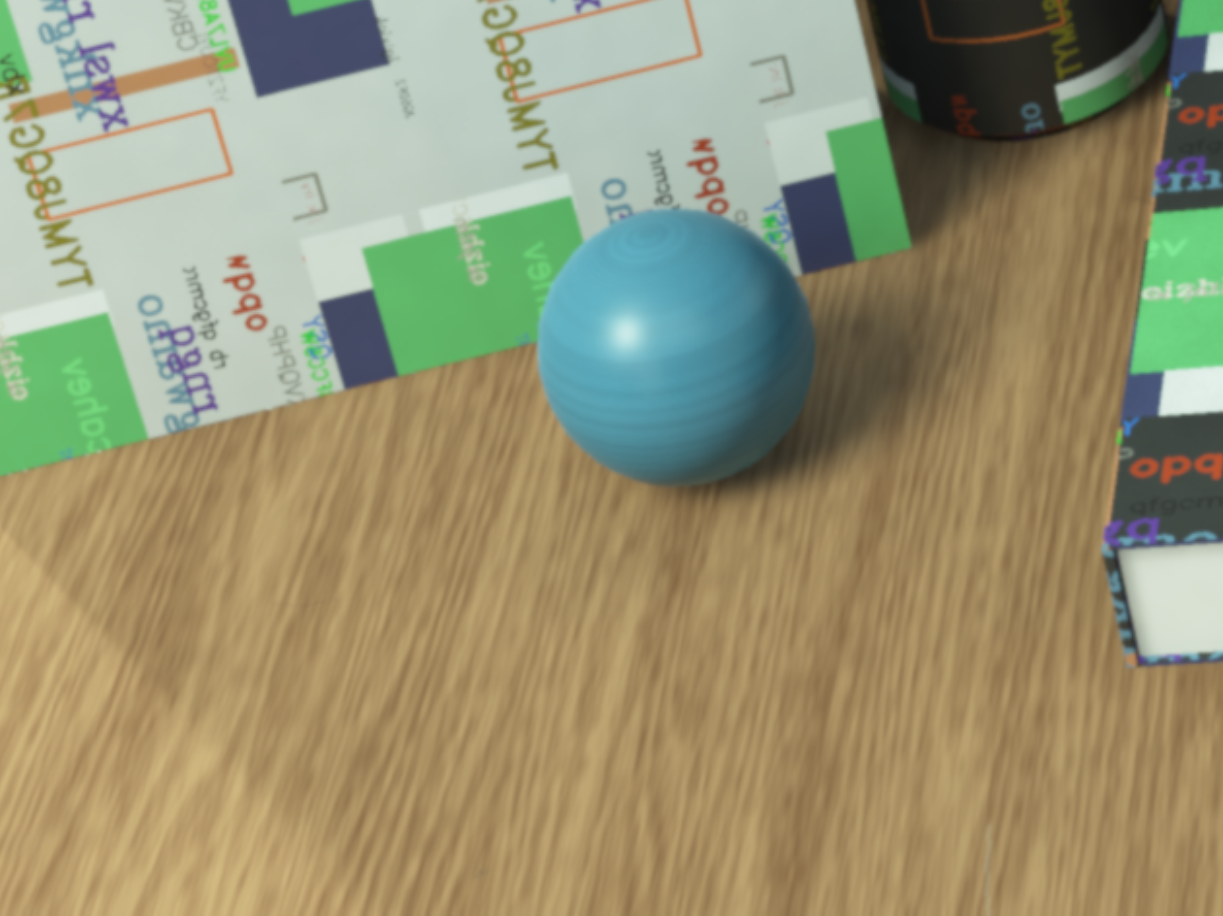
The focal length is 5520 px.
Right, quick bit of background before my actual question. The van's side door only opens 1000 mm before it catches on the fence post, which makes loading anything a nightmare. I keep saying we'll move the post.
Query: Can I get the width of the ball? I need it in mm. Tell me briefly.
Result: The ball: about 56 mm.
